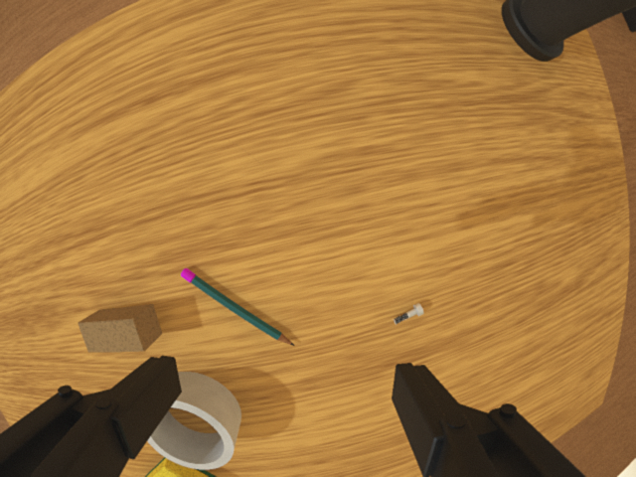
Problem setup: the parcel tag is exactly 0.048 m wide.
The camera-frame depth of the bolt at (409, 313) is 0.247 m.
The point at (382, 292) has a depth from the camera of 0.251 m.
